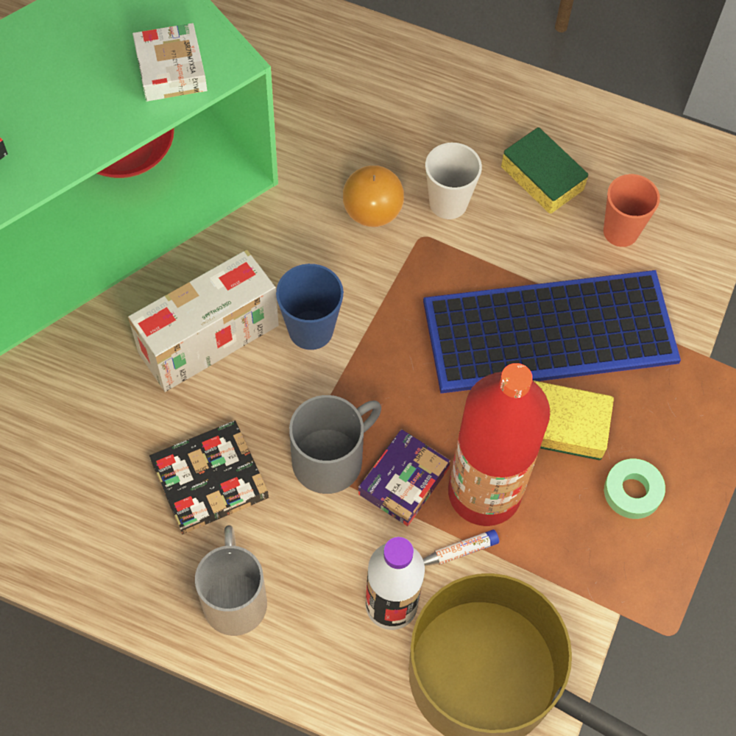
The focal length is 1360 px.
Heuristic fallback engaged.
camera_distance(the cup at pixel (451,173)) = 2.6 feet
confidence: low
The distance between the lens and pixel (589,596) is 5.1 feet.
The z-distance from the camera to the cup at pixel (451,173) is 5.8 feet.
